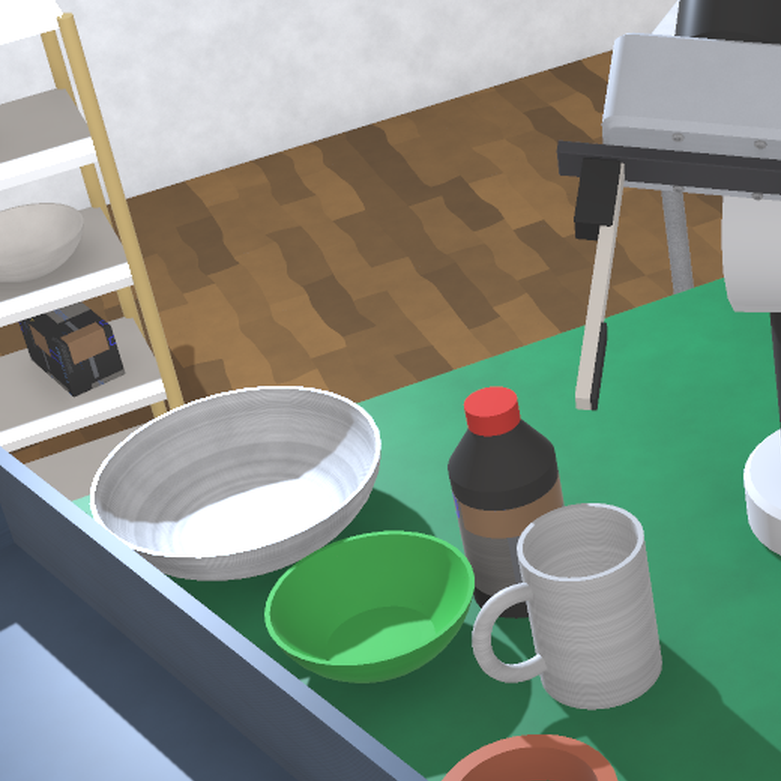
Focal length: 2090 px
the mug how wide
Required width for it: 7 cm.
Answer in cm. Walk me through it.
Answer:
Distance ≈ 111.0 cm
Endpoints: (475, 622), (652, 597)
Size in pixels = √((652 - 475)² + (622 - 597)²) = 179 px
True size = distance × size in pixels / focal length = 111.0 × 179 / 2090 = 9.5 cm
